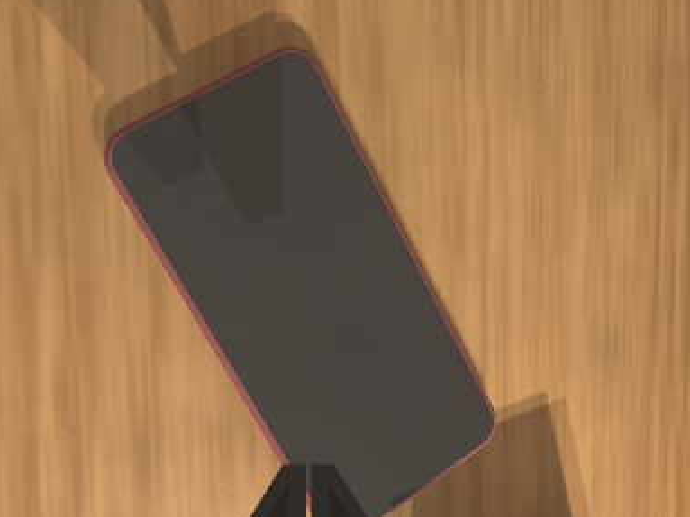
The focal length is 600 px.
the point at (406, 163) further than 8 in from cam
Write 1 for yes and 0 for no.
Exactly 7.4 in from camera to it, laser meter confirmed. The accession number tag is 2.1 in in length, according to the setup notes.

0.

